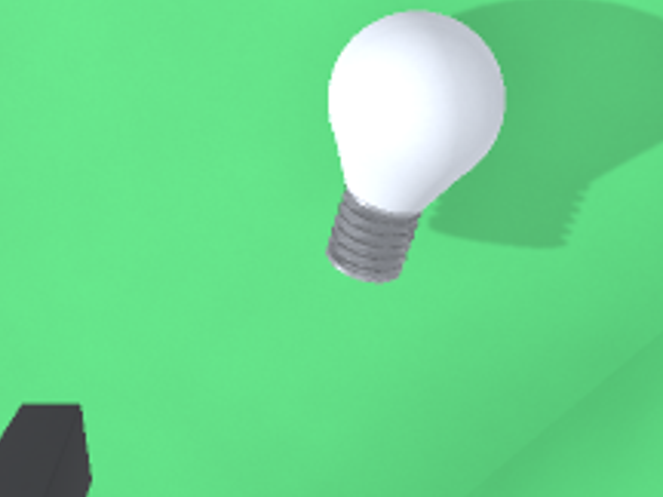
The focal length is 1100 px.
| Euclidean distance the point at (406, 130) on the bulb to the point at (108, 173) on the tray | 5.8 centimetres. |
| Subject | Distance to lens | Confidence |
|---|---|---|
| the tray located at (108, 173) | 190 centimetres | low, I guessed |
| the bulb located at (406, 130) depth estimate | 14 centimetres. |
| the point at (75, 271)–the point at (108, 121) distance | 2.8 centimetres. |
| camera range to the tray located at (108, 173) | 17.6 centimetres. |
